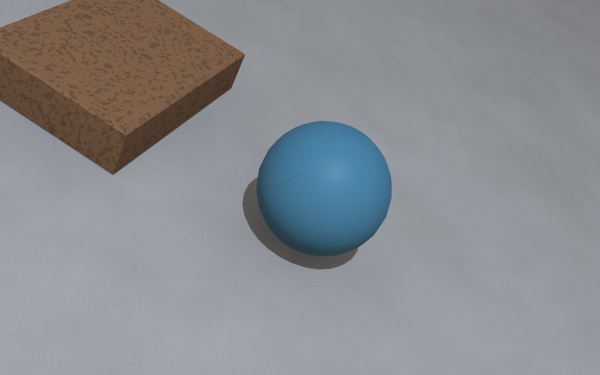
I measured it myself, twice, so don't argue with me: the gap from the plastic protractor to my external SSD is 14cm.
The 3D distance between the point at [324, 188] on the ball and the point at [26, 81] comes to 13.1cm.
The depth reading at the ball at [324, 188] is 28.5cm.
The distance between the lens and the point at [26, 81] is 30.6cm.
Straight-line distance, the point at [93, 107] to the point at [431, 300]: 16.8cm.
